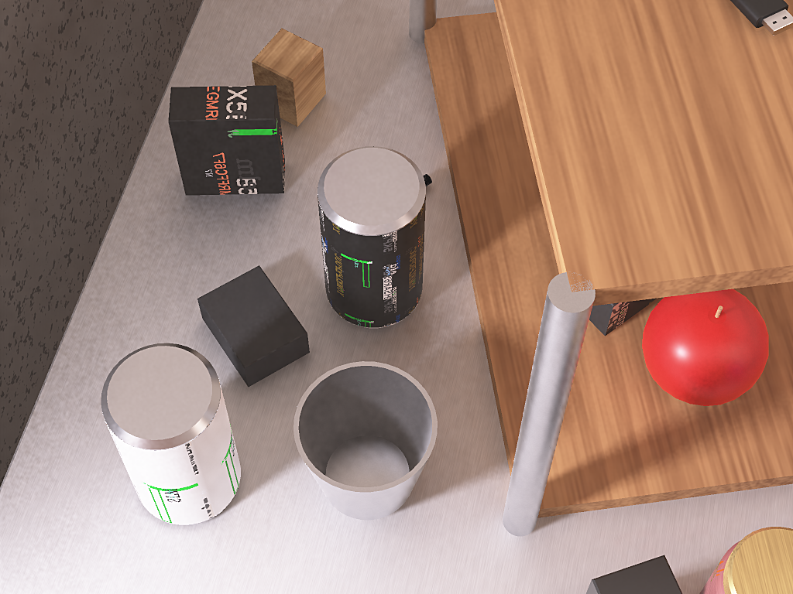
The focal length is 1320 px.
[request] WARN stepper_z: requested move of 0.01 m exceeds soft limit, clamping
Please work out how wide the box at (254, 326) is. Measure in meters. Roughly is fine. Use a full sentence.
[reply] The physical width of the box at (254, 326) comes out to 0.05 m.
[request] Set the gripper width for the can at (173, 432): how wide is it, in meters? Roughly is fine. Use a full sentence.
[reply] The physical width of the can at (173, 432) comes out to 0.06 m.
